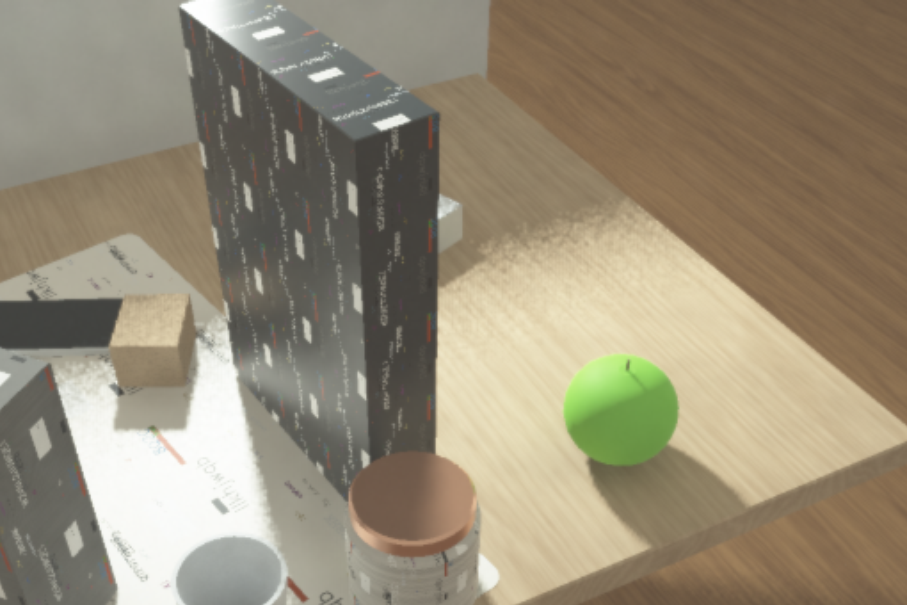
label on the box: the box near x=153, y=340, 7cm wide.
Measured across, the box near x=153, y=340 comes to 7cm.
